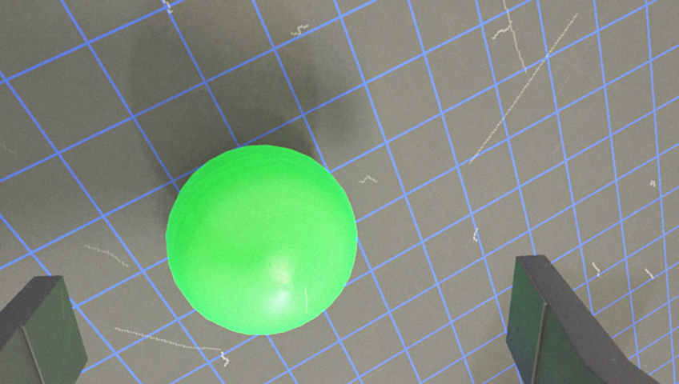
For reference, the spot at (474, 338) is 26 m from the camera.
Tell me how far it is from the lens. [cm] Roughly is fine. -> About 26 cm, going by the photo. Is 26 m a typo?
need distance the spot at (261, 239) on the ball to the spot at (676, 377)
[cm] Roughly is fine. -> I'd say 32 cm.
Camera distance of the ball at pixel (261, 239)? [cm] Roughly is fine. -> 14 cm from the camera.
